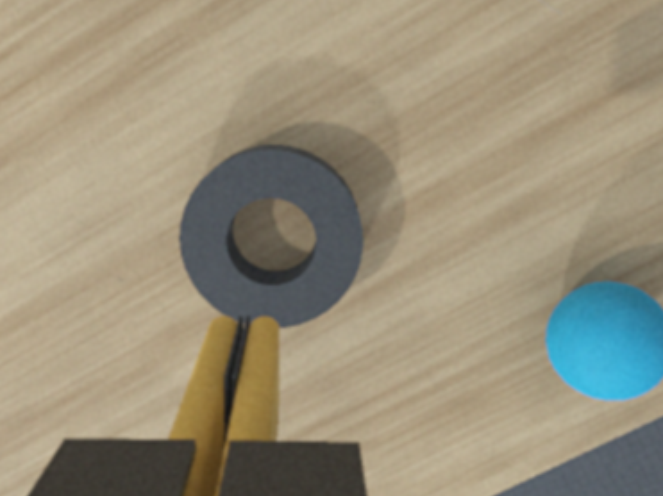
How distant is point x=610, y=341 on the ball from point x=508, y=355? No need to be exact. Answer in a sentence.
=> Measured point to point, point x=610, y=341 on the ball and point x=508, y=355 are 5 cm apart.
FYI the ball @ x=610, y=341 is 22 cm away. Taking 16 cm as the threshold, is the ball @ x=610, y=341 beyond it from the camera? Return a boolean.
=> True
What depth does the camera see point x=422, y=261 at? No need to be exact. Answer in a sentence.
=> Along the camera's viewing axis, point x=422, y=261 is 25 cm out.
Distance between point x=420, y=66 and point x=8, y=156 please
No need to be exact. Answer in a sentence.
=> A string stretched from point x=420, y=66 to point x=8, y=156 would measure 15 cm.
